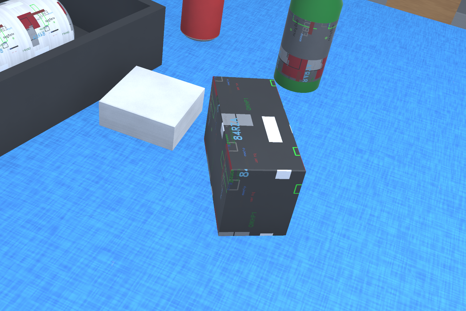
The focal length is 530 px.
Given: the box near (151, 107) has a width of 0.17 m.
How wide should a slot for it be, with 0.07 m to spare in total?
That comes to 0.24 m.
